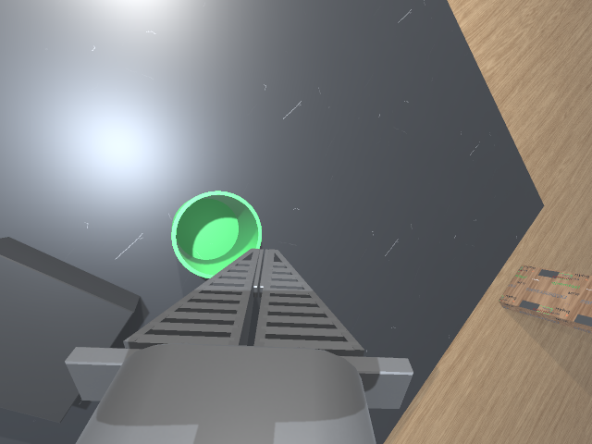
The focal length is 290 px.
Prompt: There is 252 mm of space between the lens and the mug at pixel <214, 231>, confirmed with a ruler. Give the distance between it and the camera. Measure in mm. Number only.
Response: 252

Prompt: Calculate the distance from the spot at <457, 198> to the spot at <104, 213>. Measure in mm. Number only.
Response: 396

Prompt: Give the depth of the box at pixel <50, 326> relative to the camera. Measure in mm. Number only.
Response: 178

